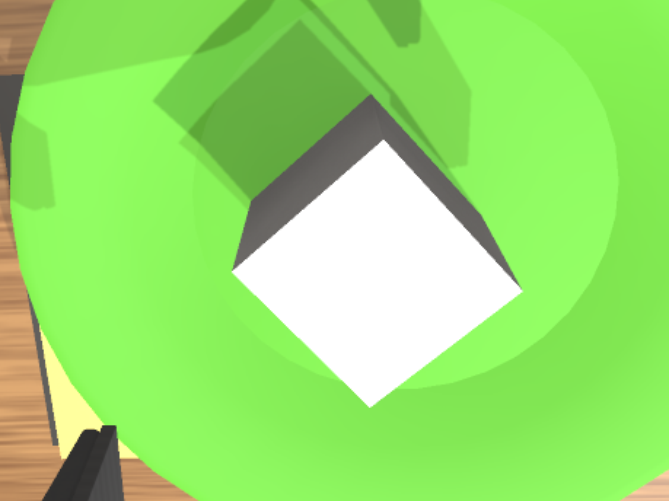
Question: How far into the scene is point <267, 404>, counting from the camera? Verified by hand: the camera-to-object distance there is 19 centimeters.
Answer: 19 centimeters

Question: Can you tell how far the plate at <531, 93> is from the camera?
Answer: 17 centimeters

